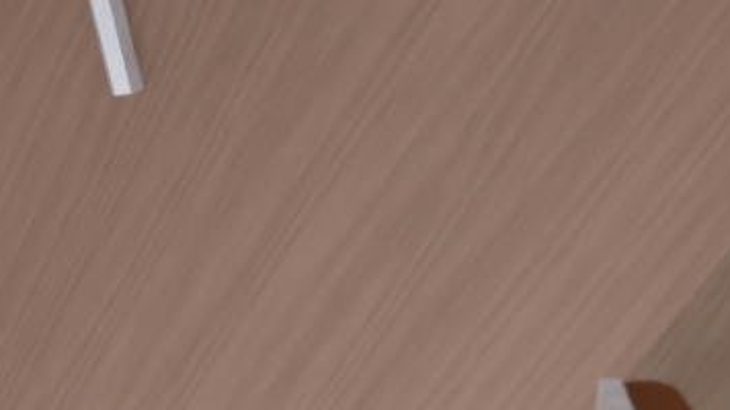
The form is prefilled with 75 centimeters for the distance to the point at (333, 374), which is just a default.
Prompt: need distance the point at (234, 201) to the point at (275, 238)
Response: 1.2 centimeters

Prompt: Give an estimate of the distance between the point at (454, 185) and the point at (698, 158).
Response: I get 5 centimeters.

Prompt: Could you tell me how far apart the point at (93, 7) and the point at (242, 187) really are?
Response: I'd say 4.8 centimeters.

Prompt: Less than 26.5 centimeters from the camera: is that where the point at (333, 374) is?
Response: yes

